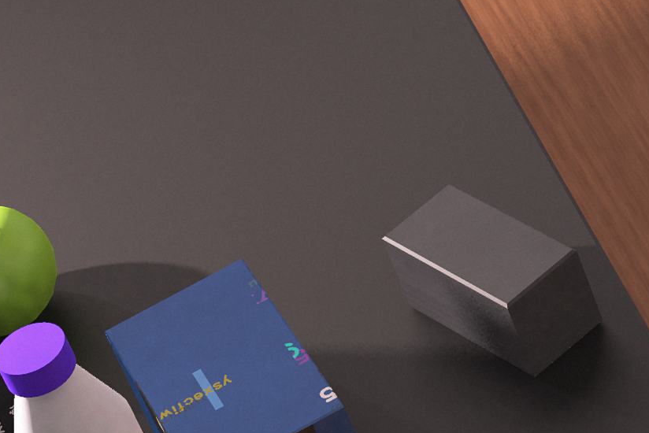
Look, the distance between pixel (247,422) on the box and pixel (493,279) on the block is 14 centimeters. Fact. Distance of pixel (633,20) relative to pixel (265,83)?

Around 123 centimeters.

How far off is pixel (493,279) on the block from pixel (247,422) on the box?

14 centimeters.

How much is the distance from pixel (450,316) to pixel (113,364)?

Around 18 centimeters.

